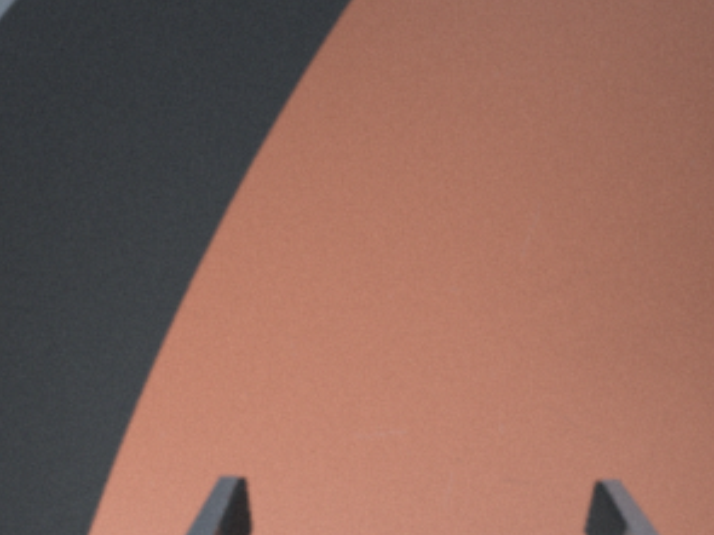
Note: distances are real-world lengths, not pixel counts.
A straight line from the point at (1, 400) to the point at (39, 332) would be 26cm long.
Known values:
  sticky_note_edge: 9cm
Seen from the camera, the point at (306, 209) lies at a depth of 37cm.
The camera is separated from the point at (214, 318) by 36cm.
